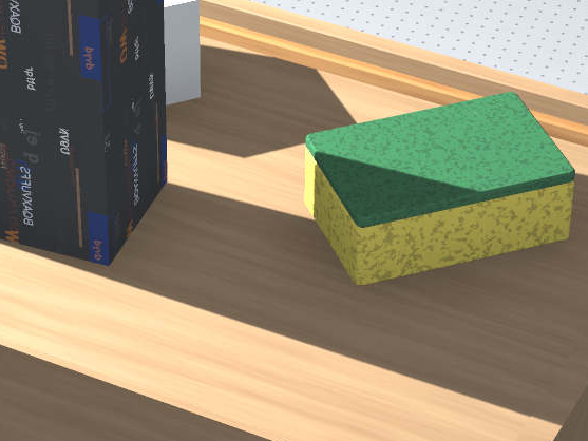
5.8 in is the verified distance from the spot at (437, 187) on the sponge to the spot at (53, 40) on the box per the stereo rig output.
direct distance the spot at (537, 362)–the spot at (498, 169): 3 in.
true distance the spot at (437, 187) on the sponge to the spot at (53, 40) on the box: 5.8 in.
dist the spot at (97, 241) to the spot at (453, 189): 5 in.
